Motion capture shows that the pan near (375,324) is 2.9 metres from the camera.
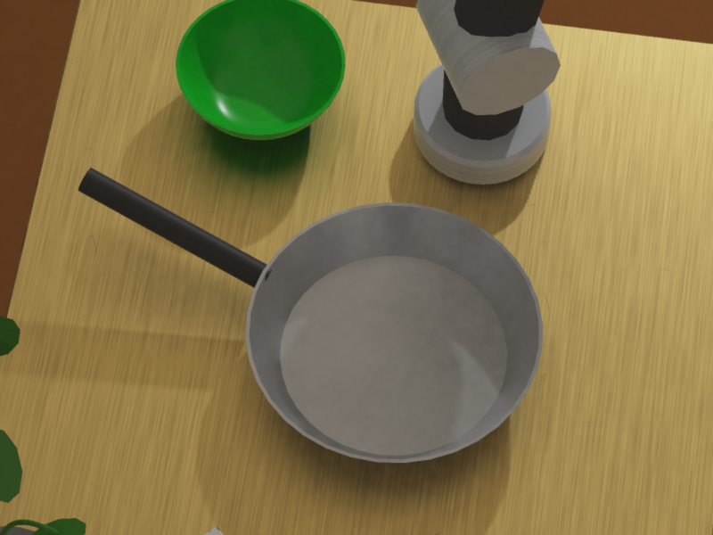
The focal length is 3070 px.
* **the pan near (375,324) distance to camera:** 2.9 metres.
